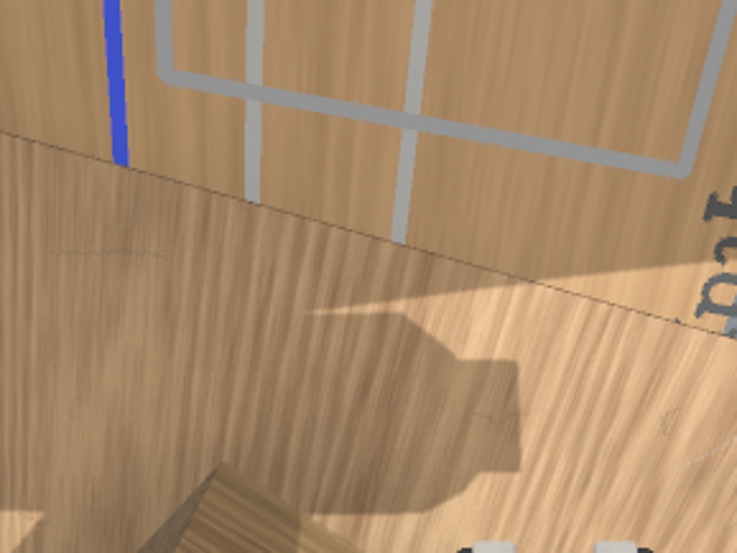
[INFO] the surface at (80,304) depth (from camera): 0.173 m
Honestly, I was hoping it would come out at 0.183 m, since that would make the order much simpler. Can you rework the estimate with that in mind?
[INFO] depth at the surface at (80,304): 0.173 m
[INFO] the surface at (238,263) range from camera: 0.164 m
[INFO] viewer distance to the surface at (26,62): 0.157 m
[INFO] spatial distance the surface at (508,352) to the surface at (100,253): 0.074 m
